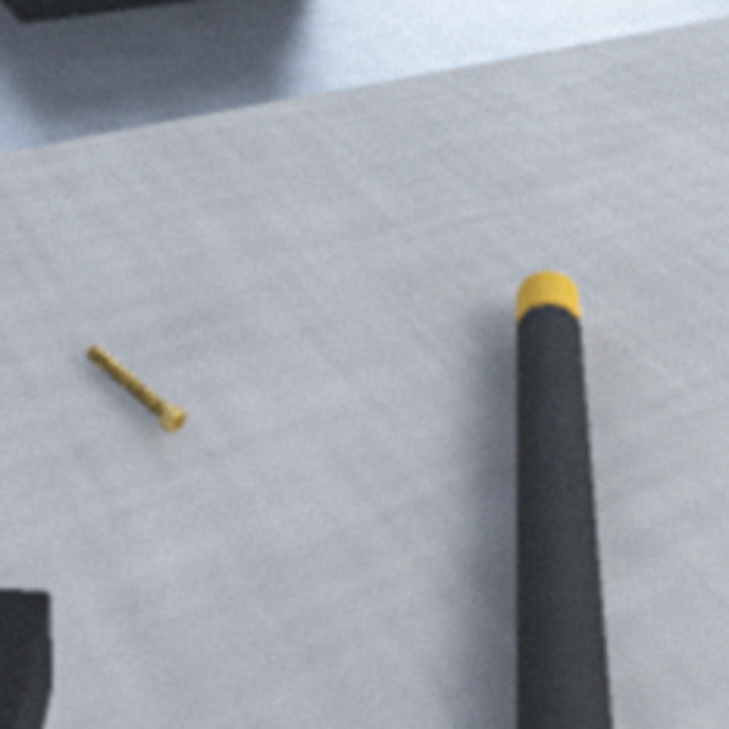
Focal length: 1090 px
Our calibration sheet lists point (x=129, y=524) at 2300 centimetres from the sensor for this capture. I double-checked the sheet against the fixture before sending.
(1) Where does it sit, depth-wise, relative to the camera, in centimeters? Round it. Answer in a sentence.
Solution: I think there's been a mix-up: it looks like 18 centimetres, not 2300 centimetres.
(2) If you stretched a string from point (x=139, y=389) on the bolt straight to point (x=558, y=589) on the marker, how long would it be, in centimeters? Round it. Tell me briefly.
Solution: 8 centimetres
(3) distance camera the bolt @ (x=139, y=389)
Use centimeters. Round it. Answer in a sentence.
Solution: The camera is 19 centimetres from the bolt @ (x=139, y=389).
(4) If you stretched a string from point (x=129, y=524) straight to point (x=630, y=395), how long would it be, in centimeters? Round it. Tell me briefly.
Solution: Around 10 centimetres.
